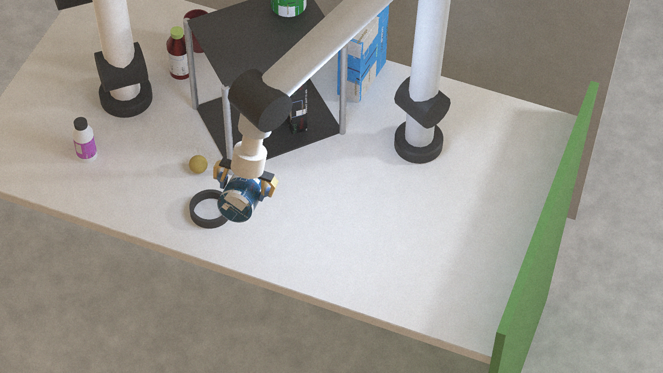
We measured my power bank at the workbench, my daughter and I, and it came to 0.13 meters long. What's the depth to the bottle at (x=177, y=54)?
Around 3.3 meters.
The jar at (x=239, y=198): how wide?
It's about 0.07 meters across.
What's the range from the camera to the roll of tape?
Its depth is about 3.09 meters.
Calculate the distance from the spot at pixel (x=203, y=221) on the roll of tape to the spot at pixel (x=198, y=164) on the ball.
It's about 0.15 meters.
